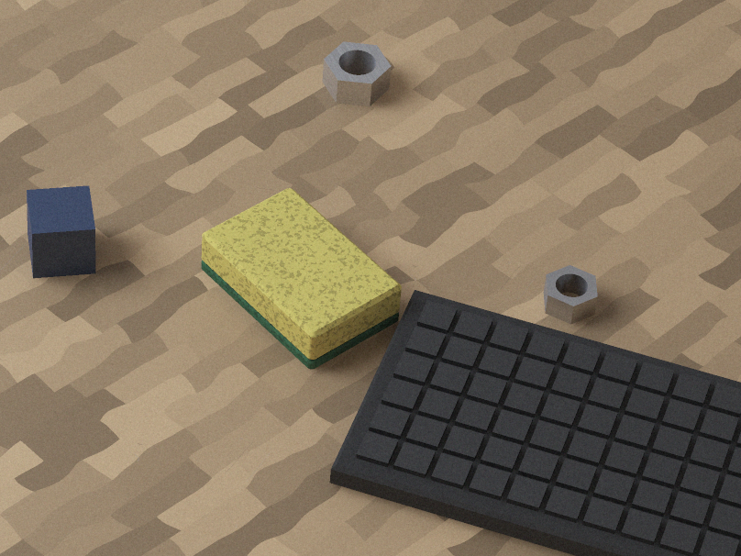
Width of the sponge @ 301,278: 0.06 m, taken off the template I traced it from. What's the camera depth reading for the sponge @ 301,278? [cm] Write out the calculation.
True span ~ 6.0 cm (from the question)
Opposite edges: (259, 321), (341, 232)
Span in the image = sqrt((341 - 259)**2 + (321 - 232)**2) = 121 px
Focal length ~ 3090 px
Distance = focal length * true span / span in the image = 3090 * 6.0 / 121 = 153.2 cm
